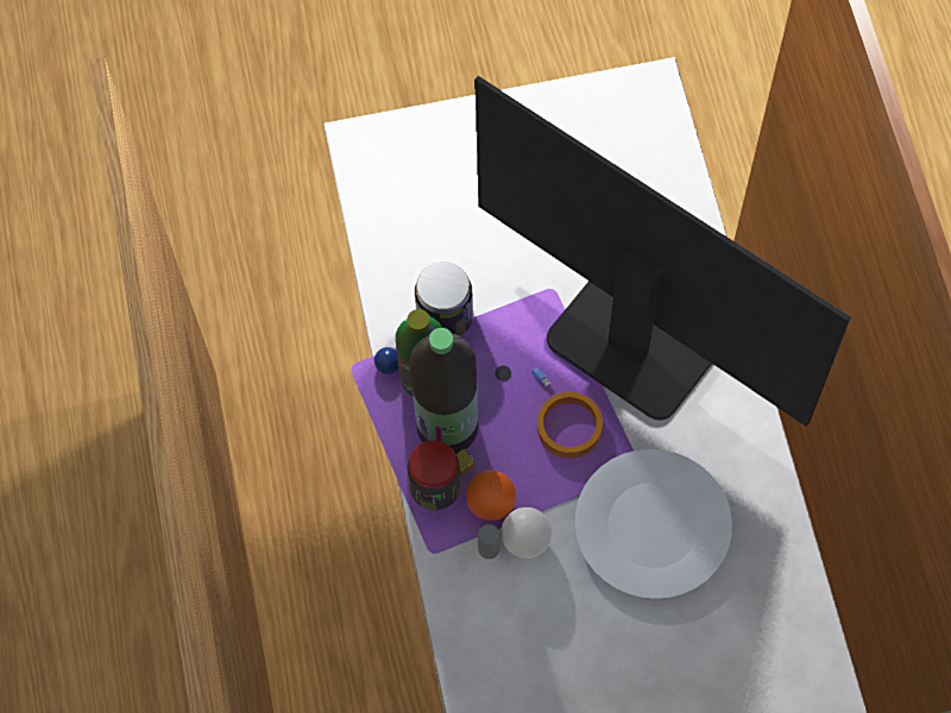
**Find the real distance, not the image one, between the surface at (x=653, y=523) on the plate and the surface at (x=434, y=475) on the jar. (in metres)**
The Euclidean distance from the surface at (x=653, y=523) on the plate to the surface at (x=434, y=475) on the jar measures 0.32 metres.

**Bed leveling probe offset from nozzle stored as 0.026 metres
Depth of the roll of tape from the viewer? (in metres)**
Measured from the camera, the roll of tape is 2.77 metres away.

